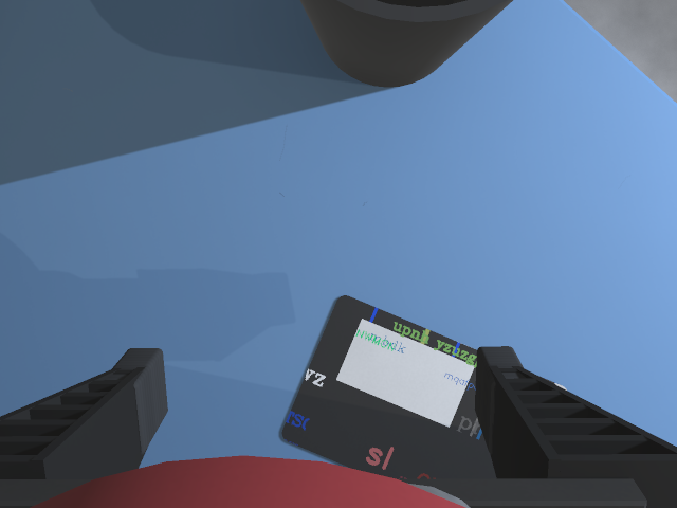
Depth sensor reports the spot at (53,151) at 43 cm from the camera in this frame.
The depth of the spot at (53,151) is 43 cm.
